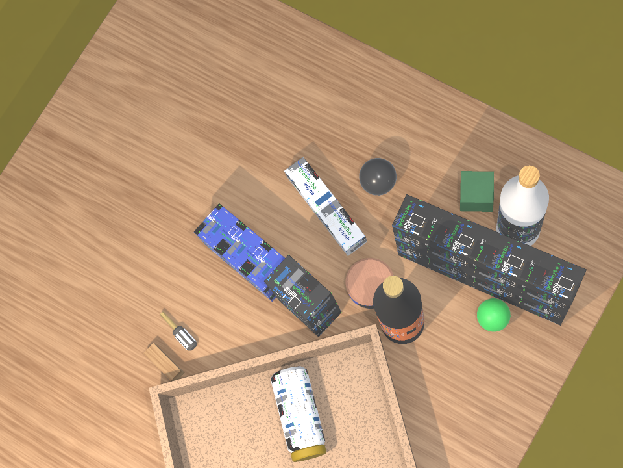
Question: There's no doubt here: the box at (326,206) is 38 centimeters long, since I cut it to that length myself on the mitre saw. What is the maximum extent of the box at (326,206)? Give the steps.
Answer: Real size ≈ 38.0 cm (as stated)
So the length is 38.0 cm.
